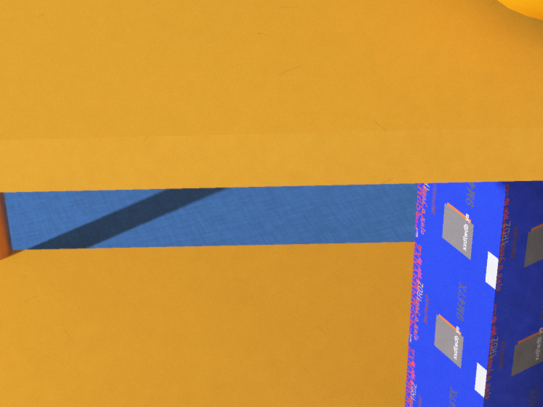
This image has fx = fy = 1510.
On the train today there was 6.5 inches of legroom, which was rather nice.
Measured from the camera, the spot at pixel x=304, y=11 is 14.6 inches away.
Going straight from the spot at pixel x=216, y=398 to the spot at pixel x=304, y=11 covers 11.2 inches.
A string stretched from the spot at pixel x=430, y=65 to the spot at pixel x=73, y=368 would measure 12.9 inches.
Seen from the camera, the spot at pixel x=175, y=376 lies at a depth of 24.9 inches.
